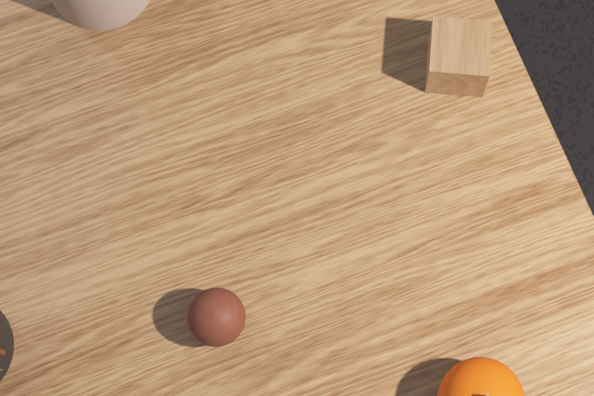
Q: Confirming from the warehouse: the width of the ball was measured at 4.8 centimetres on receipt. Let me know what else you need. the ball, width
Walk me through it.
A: True span = 4.8 cm, as given
No estimate is needed, so the answer is 4.8 cm.
